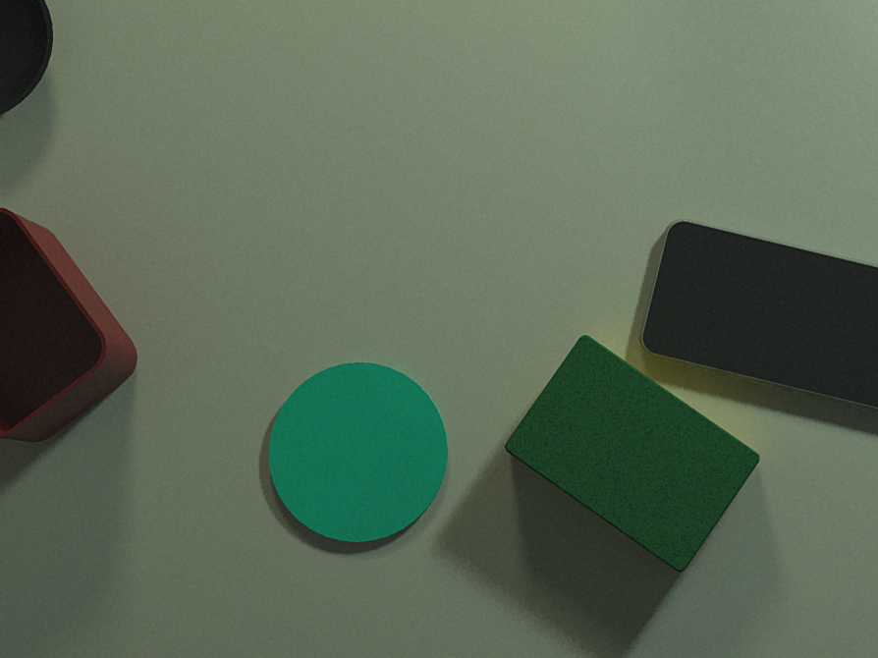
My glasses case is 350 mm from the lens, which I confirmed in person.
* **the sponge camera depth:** 979 mm.
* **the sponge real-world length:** 106 mm.
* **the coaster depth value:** 1008 mm.
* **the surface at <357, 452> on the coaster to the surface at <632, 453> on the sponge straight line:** 141 mm.
